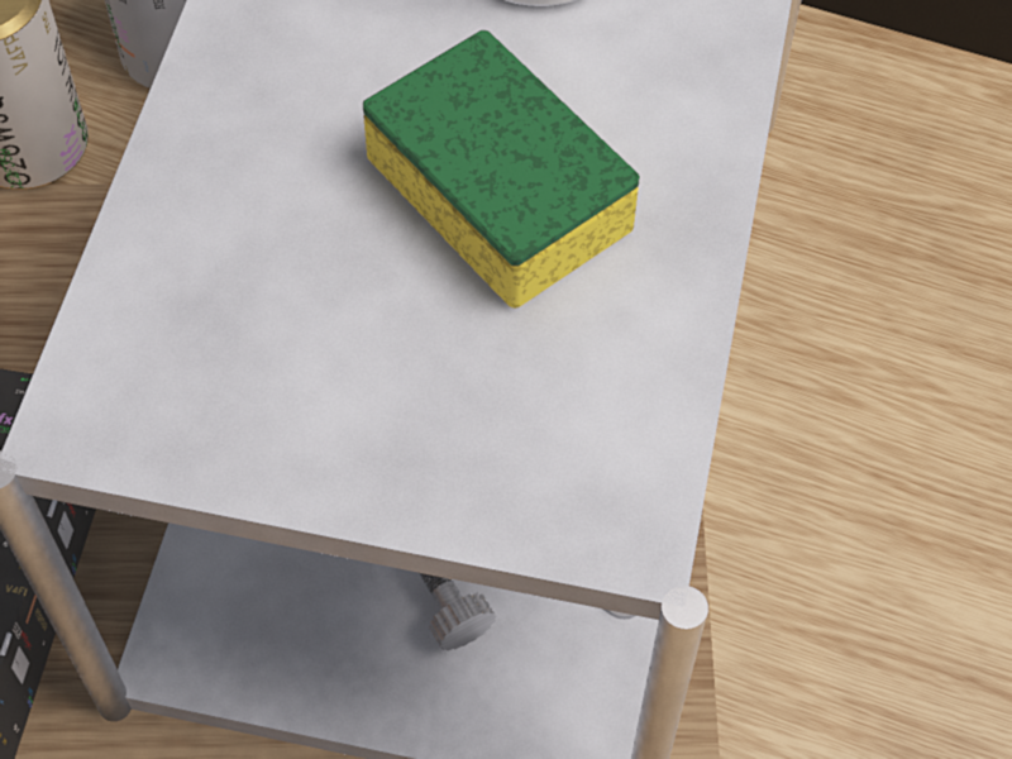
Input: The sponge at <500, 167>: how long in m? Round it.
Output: 0.1
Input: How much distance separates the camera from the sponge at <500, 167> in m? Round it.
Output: 0.64
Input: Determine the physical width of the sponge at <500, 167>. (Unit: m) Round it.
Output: 0.07
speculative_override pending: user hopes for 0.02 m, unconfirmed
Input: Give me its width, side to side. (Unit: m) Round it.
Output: 0.07
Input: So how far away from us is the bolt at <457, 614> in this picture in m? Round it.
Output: 0.79
